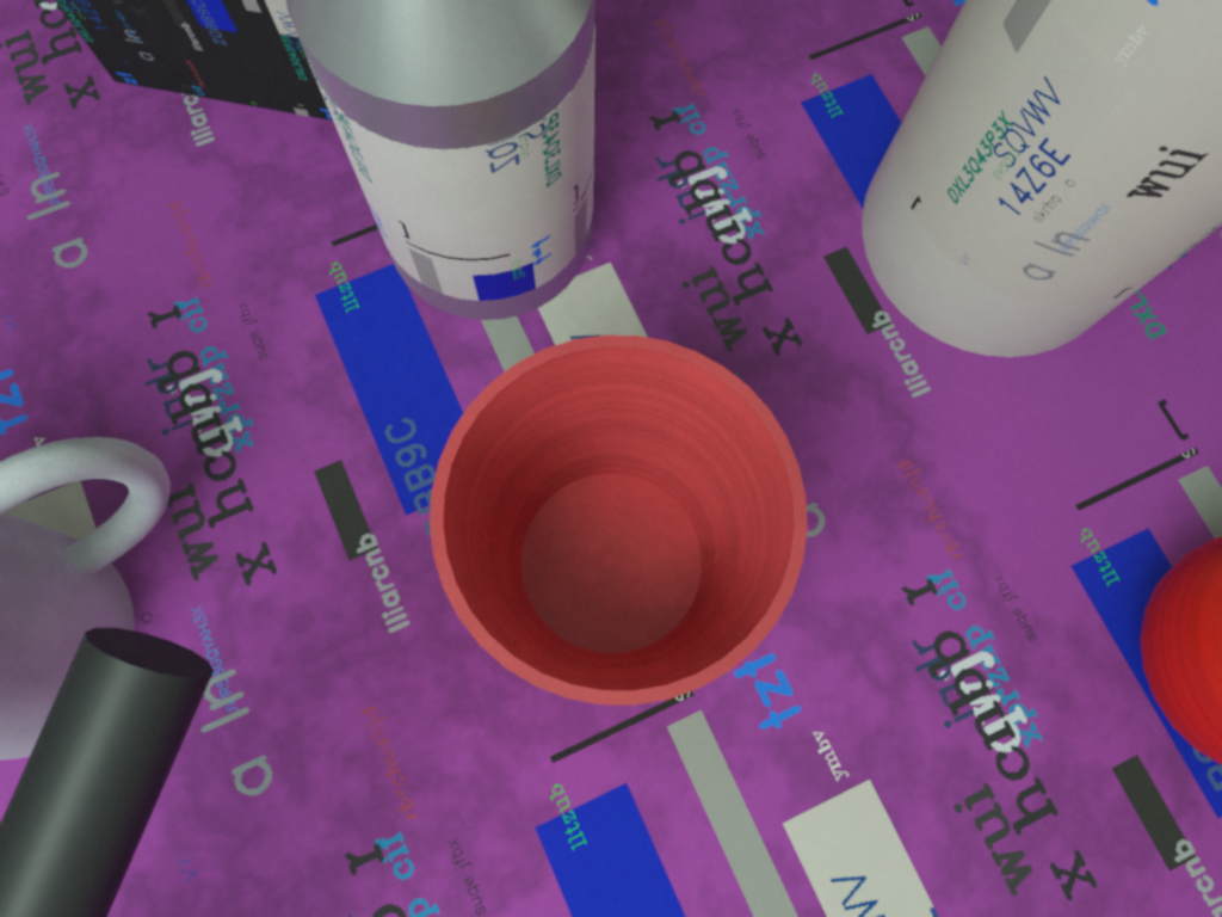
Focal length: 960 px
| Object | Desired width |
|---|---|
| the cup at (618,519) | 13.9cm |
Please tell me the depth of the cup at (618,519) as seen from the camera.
The camera is 28.9cm from the cup at (618,519).
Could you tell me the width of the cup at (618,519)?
Looks like 8.5cm.
